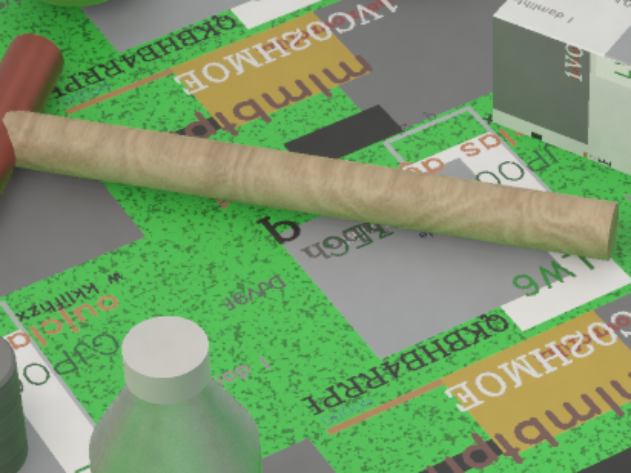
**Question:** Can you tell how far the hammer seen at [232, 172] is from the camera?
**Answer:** about 139.4 centimetres

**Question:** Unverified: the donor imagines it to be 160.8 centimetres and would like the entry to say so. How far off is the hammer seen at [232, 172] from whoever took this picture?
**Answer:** about 139.4 centimetres

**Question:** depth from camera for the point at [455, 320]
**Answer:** about 135.5 centimetres

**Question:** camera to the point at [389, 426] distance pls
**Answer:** about 131.3 centimetres

